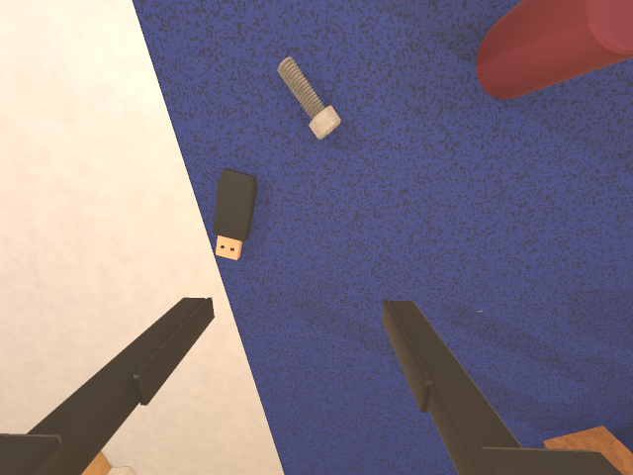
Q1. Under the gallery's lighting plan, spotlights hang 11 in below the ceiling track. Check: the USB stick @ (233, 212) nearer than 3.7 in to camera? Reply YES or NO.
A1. NO

